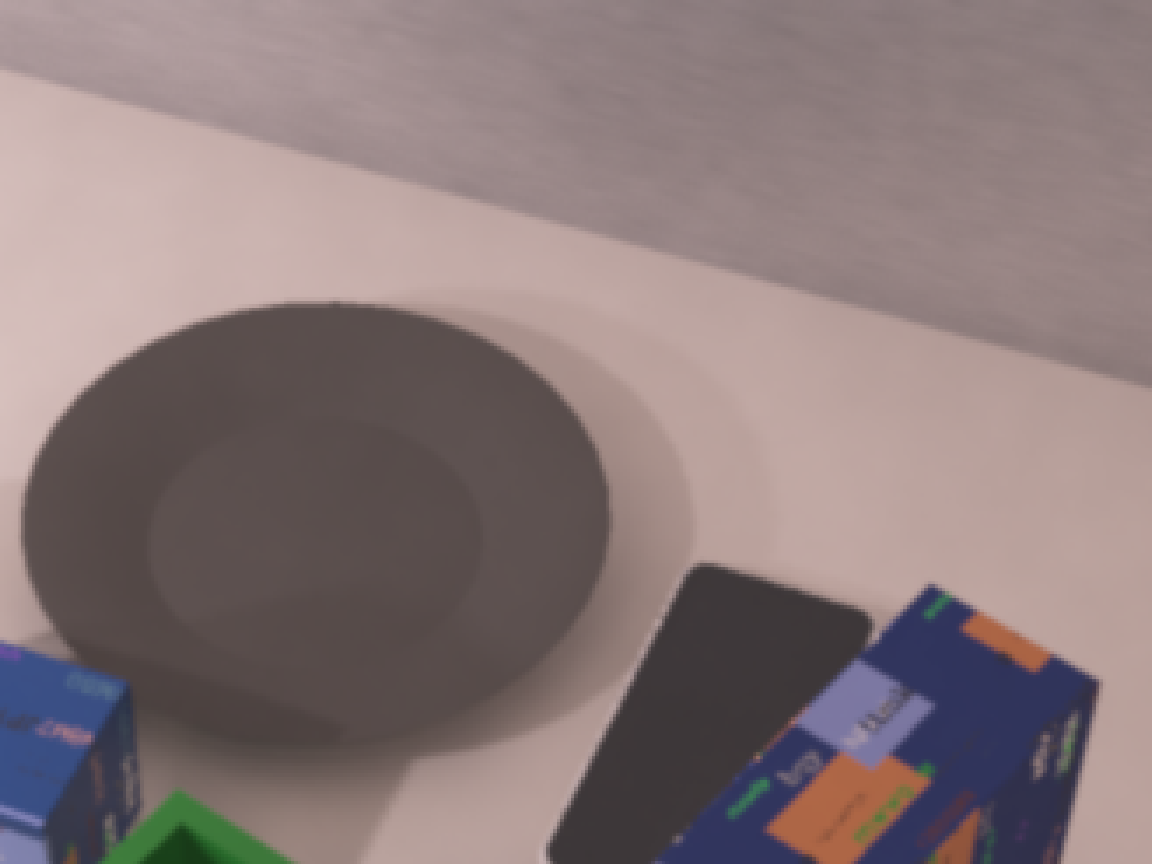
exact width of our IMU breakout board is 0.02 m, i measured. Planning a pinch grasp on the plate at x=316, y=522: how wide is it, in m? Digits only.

0.22

